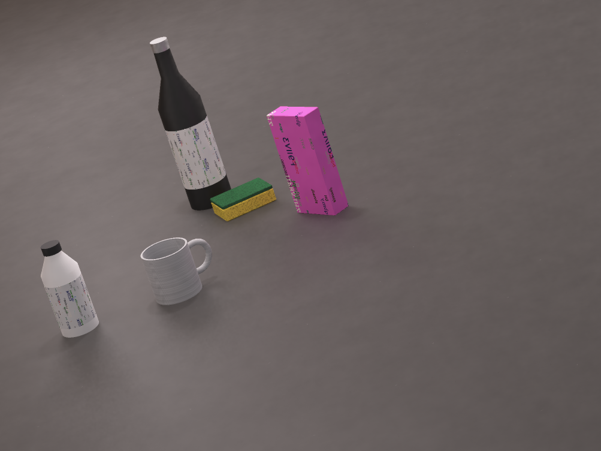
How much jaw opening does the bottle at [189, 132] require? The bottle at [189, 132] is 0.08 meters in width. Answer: 0.08 meters
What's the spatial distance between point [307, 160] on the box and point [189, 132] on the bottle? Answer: 0.29 meters
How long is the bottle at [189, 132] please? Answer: 0.31 meters
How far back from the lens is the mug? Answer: 3.32 meters
